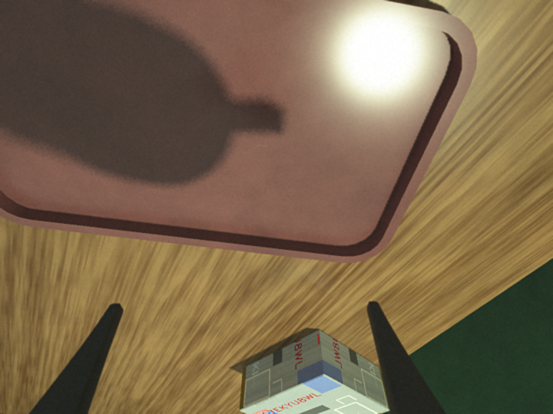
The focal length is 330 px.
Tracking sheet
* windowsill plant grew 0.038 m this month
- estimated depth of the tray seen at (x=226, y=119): 0.183 m
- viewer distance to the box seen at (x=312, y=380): 0.285 m
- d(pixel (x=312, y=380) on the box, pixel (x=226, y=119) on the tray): 0.229 m
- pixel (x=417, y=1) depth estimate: 0.151 m
